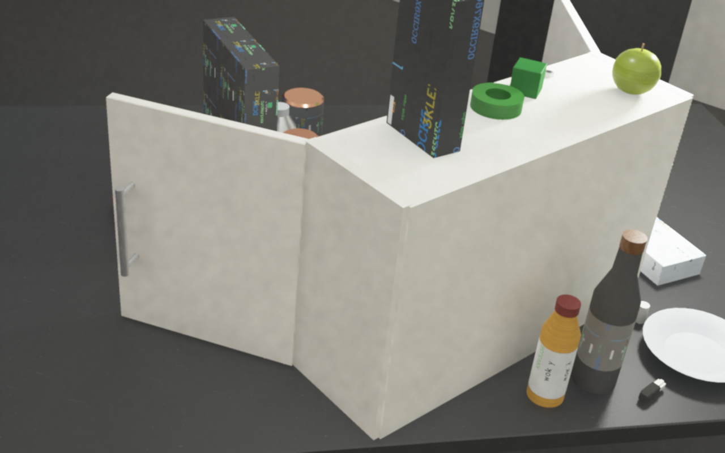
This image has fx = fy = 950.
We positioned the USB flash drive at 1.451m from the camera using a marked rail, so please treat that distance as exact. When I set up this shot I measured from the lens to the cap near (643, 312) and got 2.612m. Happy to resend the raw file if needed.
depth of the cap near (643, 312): 2.612m
